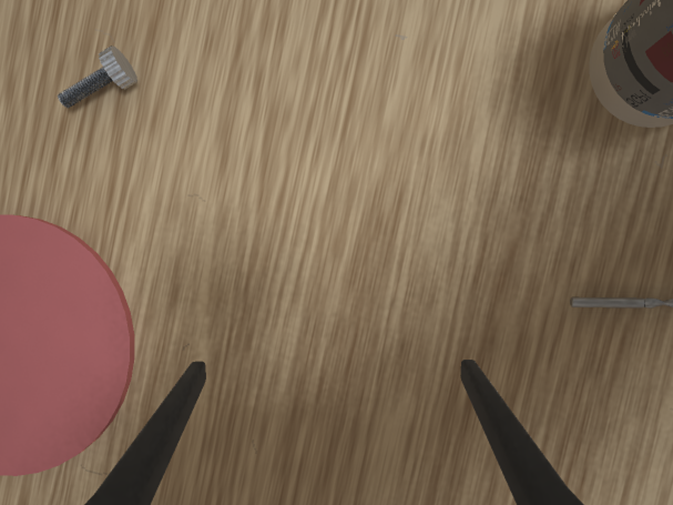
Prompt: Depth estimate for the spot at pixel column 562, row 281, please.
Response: 20.1 centimeters

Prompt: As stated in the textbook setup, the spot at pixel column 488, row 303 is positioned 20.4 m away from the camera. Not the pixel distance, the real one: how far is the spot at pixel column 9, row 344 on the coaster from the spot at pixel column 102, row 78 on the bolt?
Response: 10.5 centimeters

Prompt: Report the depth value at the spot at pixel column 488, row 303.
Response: Roughly 20.4 centimeters. The 20.4 m figure must have the wrong number or unit.

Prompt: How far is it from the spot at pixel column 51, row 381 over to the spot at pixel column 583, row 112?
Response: 21.6 centimeters

